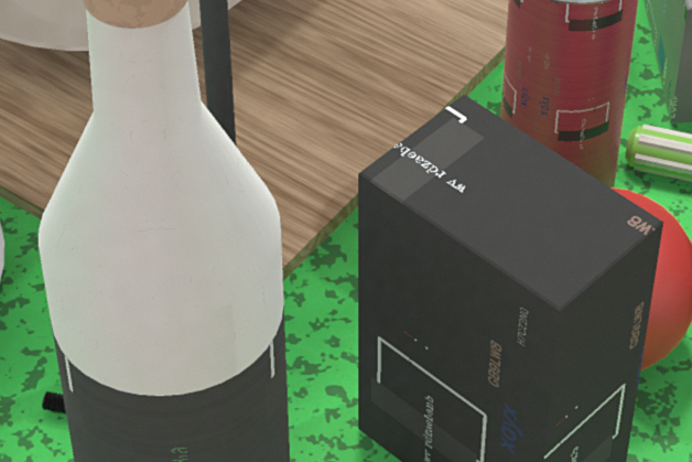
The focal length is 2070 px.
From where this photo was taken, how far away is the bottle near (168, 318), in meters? About 0.631 meters.
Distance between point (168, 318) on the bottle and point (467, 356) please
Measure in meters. About 0.149 meters.
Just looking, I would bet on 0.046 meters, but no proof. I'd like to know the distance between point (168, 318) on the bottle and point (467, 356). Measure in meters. About 0.149 meters.
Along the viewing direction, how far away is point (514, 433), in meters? About 0.749 meters.
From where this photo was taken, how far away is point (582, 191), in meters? About 0.719 meters.
